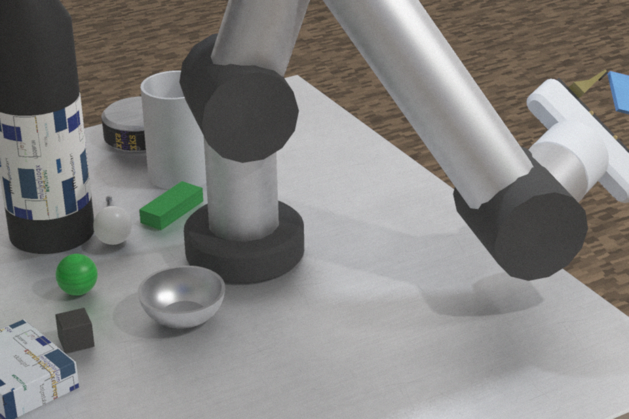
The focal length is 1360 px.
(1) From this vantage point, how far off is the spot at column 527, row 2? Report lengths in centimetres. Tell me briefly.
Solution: Estimated at 371.5 cm.
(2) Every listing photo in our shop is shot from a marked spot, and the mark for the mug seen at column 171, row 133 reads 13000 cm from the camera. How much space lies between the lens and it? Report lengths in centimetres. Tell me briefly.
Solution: Roughly 144.4 cm. The 13000 cm figure must have the wrong number or unit.
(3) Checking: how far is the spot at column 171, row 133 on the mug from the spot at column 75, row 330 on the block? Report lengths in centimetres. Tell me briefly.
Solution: It's about 30.5 cm.
